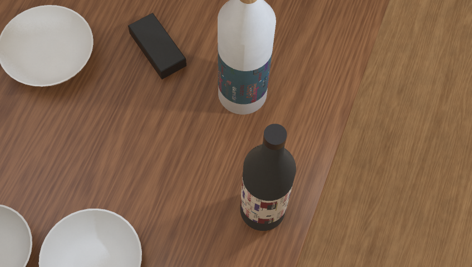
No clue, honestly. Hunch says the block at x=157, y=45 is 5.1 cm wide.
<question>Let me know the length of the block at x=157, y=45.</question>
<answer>About 12.1 cm</answer>
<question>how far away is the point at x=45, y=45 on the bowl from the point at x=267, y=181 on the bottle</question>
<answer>About 55.5 cm</answer>
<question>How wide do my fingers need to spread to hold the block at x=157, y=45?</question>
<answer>About 5.6 cm</answer>
